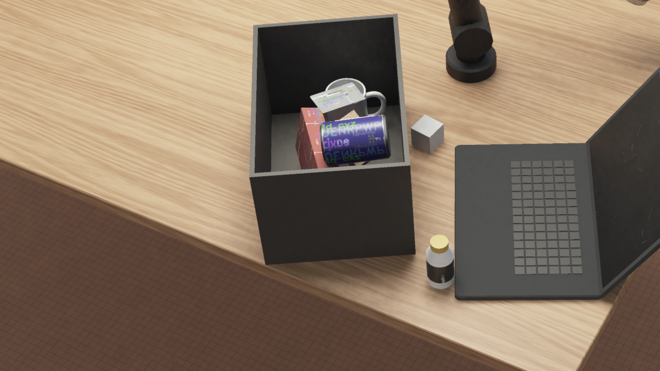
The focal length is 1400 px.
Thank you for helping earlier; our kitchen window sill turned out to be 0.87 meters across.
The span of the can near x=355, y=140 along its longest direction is 0.11 meters.
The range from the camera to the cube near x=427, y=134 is 2.55 meters.
